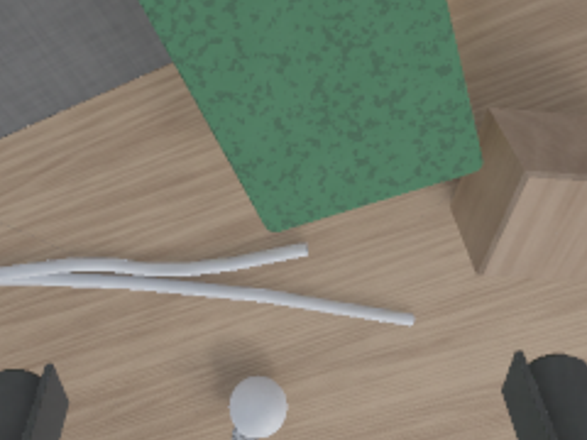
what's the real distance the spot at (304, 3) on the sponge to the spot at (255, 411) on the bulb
8 in
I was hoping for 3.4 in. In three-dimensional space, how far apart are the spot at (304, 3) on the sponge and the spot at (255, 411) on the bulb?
8 in
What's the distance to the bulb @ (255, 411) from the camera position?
11.6 in
